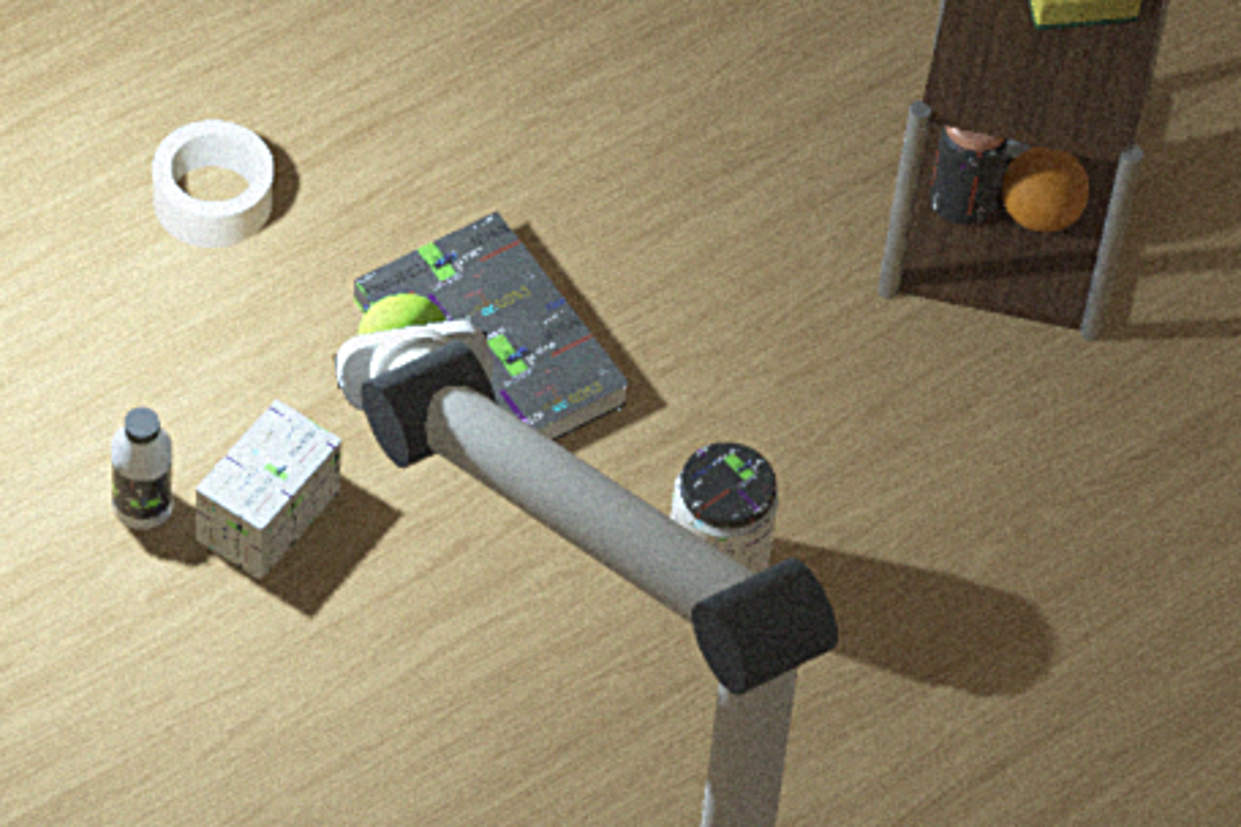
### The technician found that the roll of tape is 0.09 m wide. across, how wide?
0.09 m

